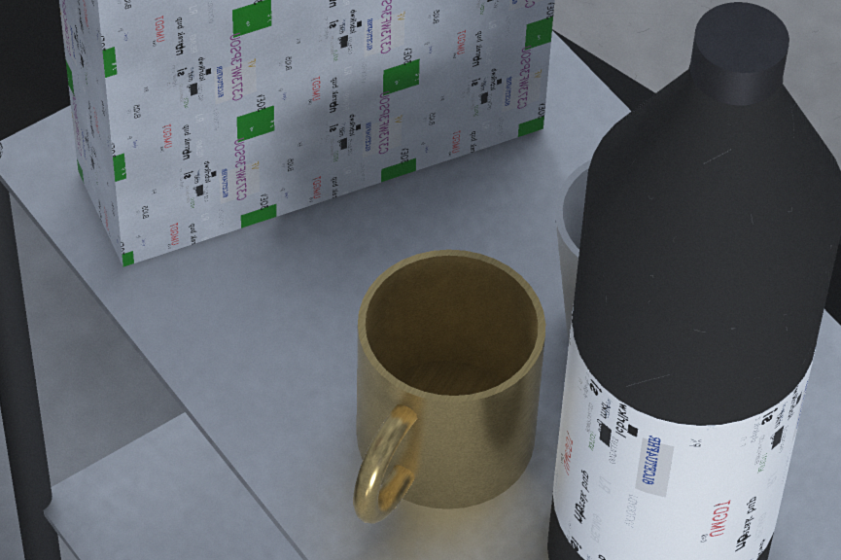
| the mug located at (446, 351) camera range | 124 centimeters |
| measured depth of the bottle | 100.5 centimeters |
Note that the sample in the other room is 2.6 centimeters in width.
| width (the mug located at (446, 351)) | 7.2 centimeters |
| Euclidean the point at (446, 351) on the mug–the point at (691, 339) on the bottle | 24.7 centimeters |
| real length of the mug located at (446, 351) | 10.6 centimeters |
